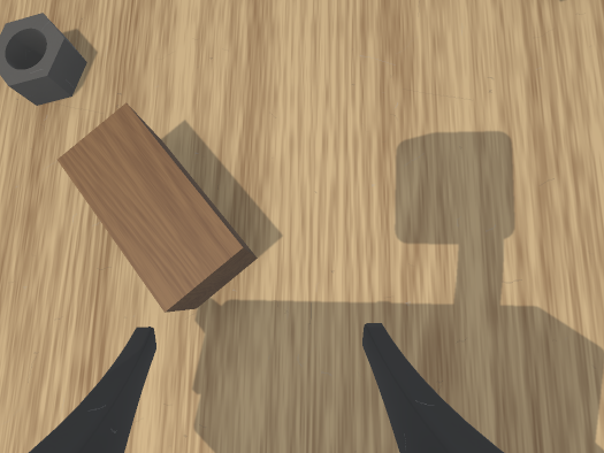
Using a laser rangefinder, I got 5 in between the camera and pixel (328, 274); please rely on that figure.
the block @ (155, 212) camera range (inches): 4
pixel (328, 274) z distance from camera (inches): 5
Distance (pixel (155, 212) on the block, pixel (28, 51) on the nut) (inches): 4
